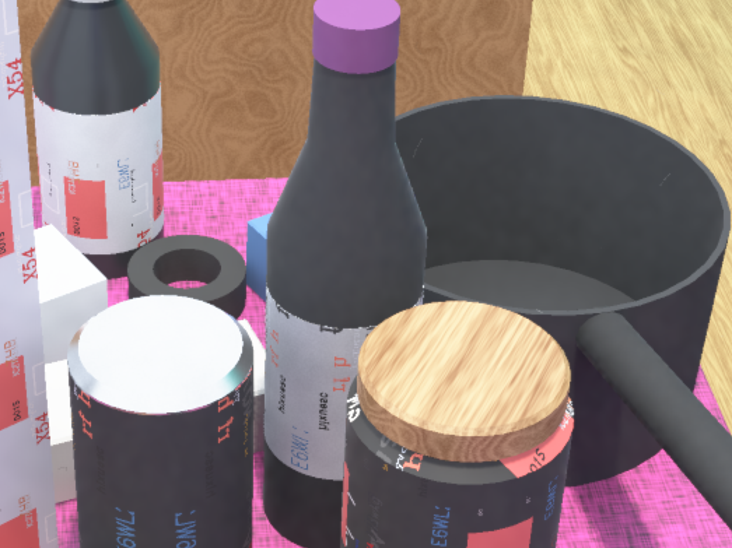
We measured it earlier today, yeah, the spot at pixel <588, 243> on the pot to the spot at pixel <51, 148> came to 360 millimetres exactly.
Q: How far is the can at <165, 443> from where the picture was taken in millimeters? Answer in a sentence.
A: In camera coordinates, the can at <165, 443> has a depth of 876 millimetres.
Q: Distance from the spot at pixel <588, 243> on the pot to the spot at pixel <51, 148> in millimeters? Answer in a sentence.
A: The segment joining the spot at pixel <588, 243> on the pot and the spot at pixel <51, 148> has a length of 360 millimetres.
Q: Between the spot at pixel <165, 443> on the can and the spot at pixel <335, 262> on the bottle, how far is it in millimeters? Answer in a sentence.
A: The direct distance between the spot at pixel <335, 262> on the bottle and the spot at pixel <165, 443> on the can works out to 123 millimetres.
